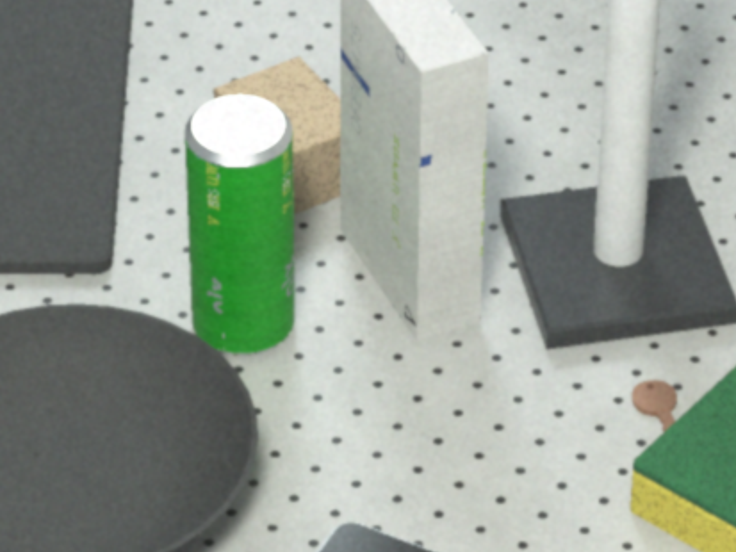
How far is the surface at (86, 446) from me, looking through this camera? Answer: around 1.82 metres
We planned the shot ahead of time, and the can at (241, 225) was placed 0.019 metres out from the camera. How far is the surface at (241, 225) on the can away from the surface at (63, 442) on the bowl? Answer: around 0.14 metres
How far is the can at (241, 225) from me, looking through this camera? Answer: I think there's been a mix-up: it looks like 1.81 metres, not 0.019 metres.
